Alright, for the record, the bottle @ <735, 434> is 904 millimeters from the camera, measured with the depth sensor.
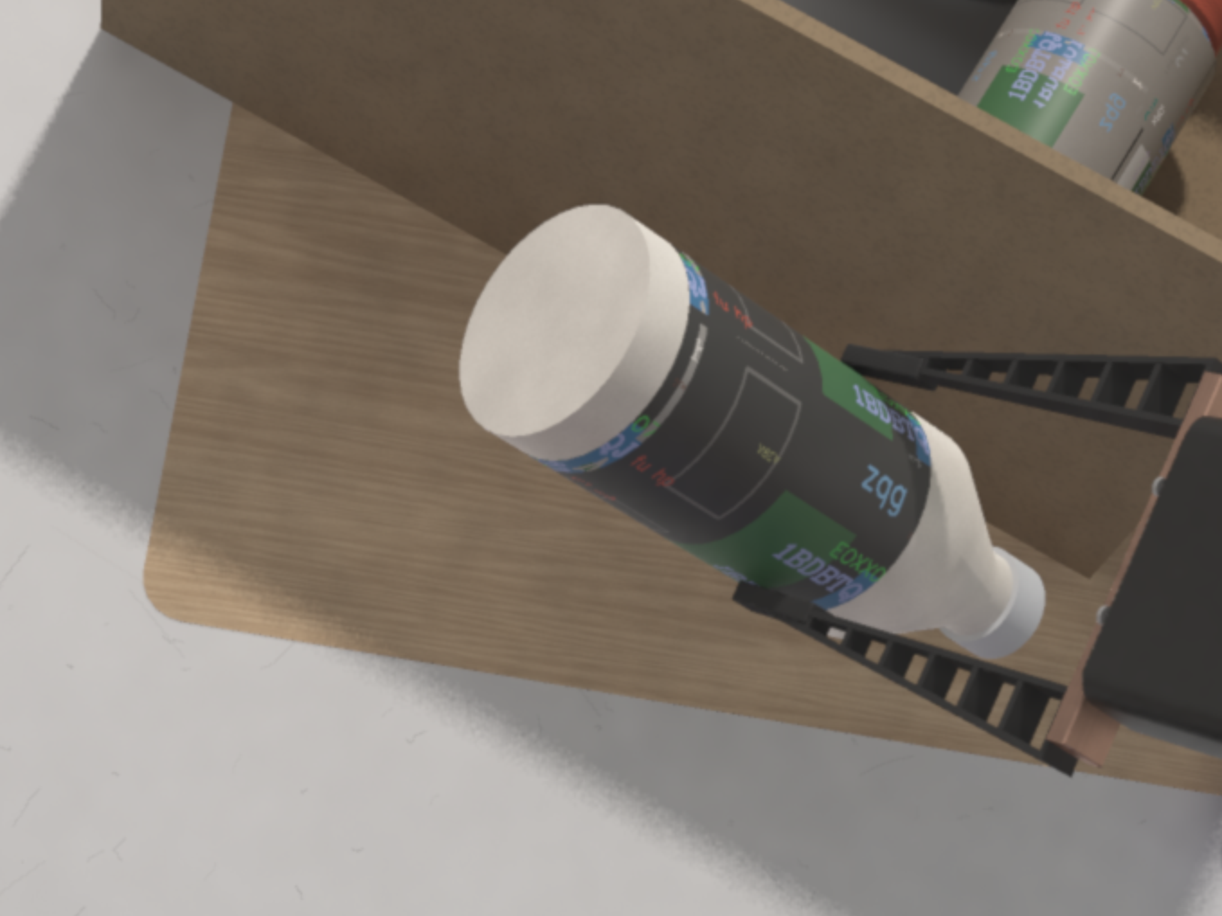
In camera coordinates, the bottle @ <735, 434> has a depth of 904 millimeters.
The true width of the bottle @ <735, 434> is 72 millimeters.
